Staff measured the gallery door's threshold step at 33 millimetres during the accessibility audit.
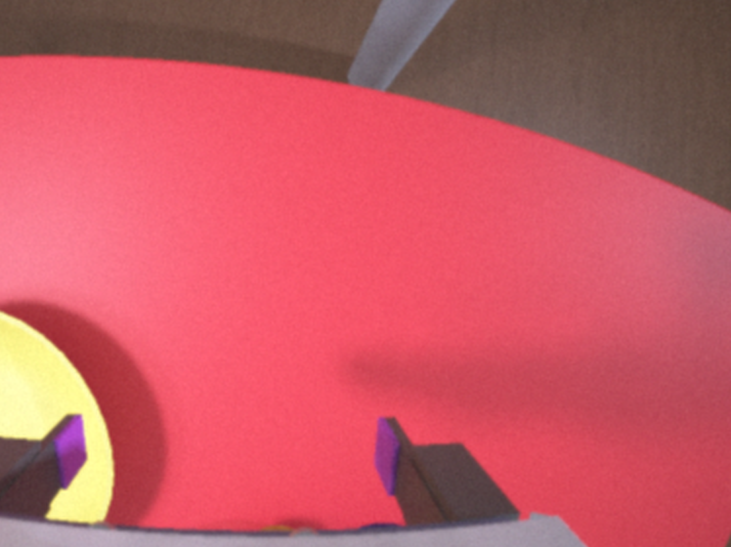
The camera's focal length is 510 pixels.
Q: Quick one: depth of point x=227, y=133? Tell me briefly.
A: Point x=227, y=133 is at a depth of 258 millimetres.
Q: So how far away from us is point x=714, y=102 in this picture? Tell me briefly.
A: The depth of point x=714, y=102 is 1298 millimetres.
